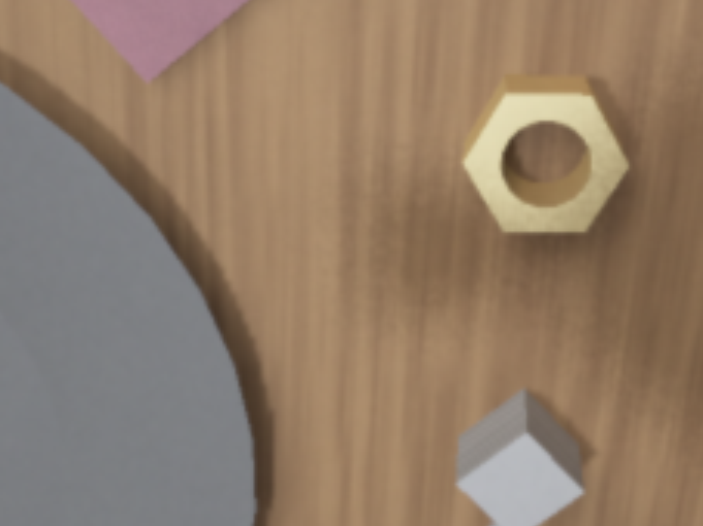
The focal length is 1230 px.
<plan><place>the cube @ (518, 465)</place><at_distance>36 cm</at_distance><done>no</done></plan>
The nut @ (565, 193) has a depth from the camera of 28.1 cm.
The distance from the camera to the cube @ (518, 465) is 29.6 cm.
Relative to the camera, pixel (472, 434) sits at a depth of 31.5 cm.
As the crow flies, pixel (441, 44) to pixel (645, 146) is 5.3 cm.
